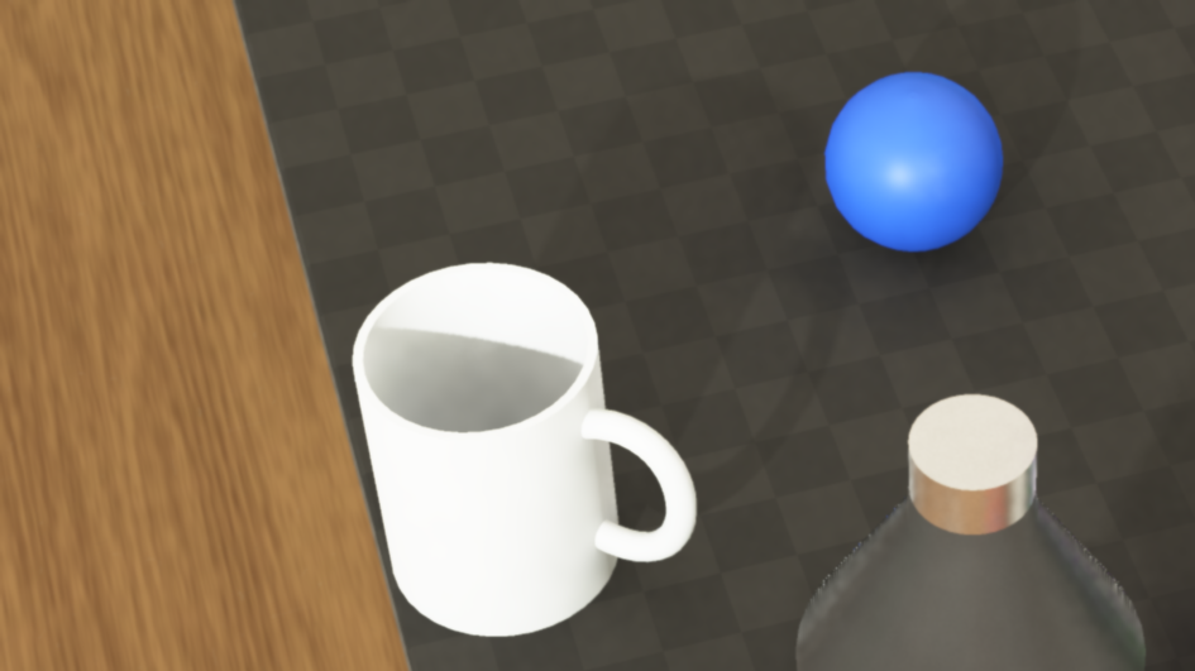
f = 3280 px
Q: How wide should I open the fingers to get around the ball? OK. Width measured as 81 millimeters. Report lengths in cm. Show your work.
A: Real size ≈ 8.1 cm (your figure)
No estimate is needed, so the answer is 8.1 cm.
